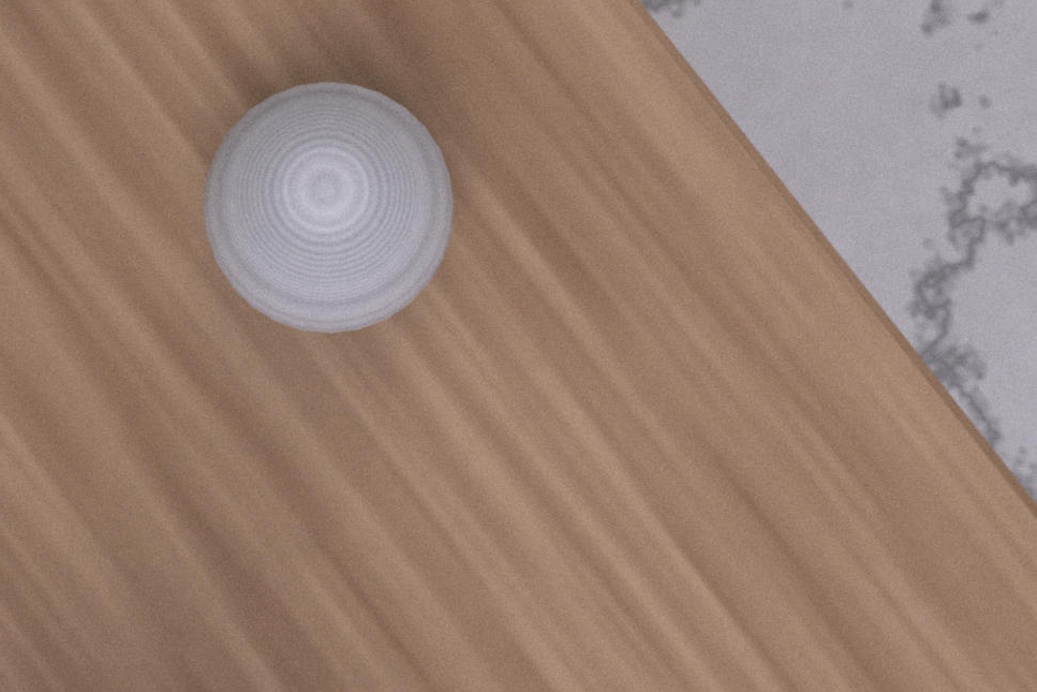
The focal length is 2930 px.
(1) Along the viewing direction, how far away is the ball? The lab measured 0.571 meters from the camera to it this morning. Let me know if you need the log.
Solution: 0.571 meters.
